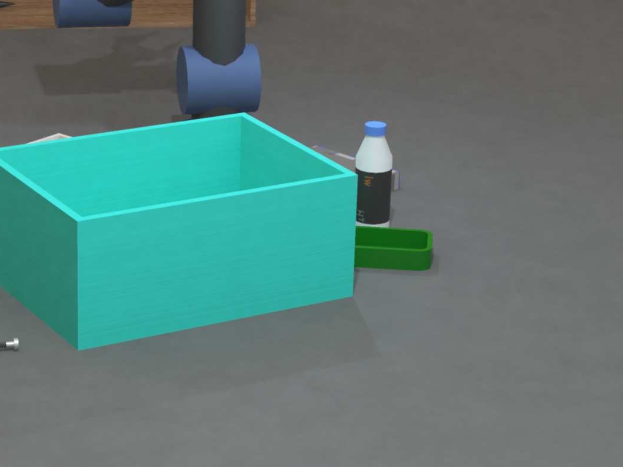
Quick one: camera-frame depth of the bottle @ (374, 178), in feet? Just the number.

10

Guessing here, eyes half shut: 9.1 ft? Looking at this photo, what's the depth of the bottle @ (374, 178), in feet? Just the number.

10

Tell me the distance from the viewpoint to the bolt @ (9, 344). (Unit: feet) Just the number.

8.7

